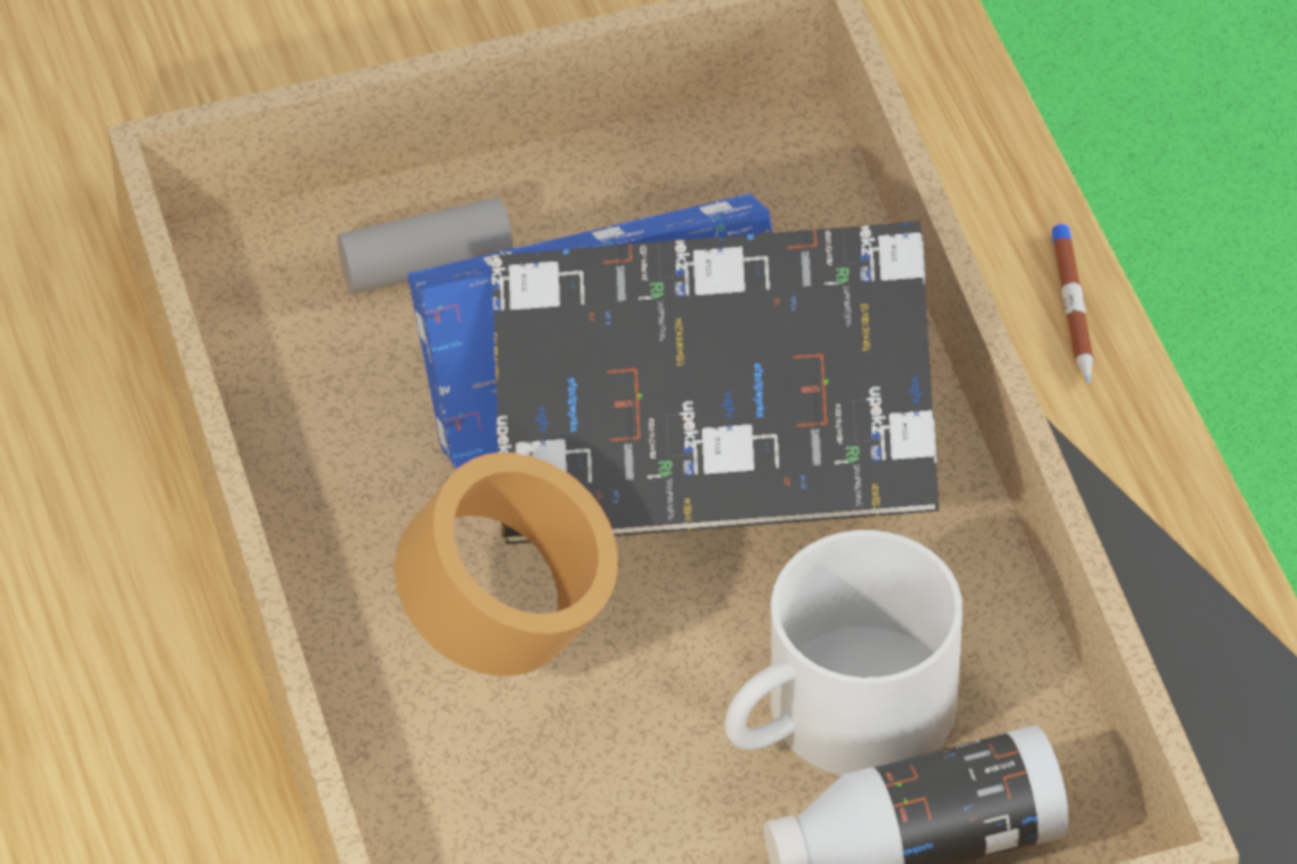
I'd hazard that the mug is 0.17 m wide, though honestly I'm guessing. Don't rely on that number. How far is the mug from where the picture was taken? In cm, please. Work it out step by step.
True span ≈ 9.4 cm
Edges: (771, 628), (957, 679)
Apparent span = √((957 − 771)² + (679 − 628)²) = 193 px
Focal length ≈ 5640 px
Distance from the camera = focal length × true span / apparent span = 5640 × 9.4 / 193 = 274.7 cm
